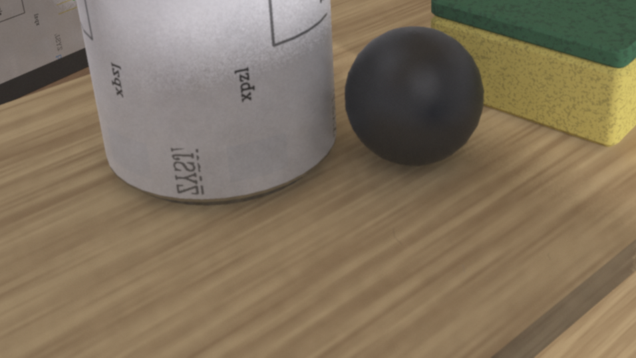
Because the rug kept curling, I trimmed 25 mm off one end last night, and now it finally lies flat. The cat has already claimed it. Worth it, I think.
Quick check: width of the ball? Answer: 38 mm.
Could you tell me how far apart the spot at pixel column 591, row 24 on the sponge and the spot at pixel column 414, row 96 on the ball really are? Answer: 65 mm.
